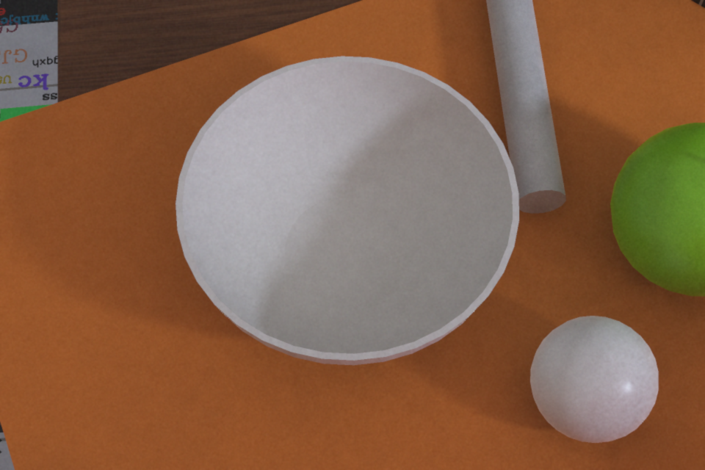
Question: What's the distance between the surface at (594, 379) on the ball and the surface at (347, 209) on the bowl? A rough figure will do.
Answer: Just about 6 inches.

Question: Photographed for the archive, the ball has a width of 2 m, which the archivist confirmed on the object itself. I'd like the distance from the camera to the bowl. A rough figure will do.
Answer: Depth: 24 inches.

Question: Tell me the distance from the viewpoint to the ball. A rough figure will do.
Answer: About 20 inches.

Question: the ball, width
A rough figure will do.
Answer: That 2 m doesn't fit this picture. I'd estimate 2 inches.

